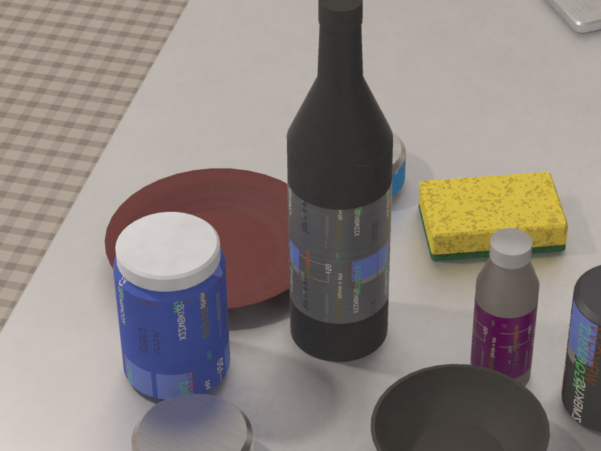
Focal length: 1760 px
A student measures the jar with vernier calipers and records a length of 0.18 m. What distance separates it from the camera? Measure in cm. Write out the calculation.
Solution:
Real size ≈ 18.0 cm (your figure)
Endpoints: (163, 213), (182, 394)
Apparent size = √((182 − 163)² + (394 − 213)²) = 182 px
Distance = focal length × real size ÷ apparent size = 1760 × 18.0 ÷ 182 = 174.1 cm
